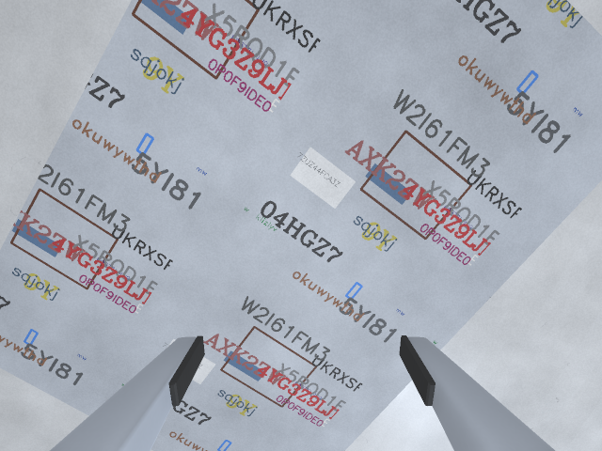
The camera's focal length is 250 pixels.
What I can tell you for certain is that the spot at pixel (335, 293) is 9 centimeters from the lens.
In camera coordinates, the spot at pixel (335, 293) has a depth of 9 centimeters.
